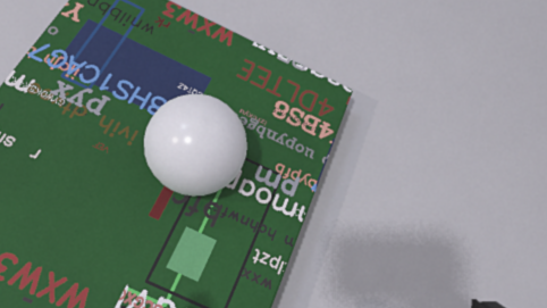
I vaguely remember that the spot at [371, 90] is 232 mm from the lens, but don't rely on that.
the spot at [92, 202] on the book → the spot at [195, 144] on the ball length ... 53 mm
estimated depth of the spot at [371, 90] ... 268 mm
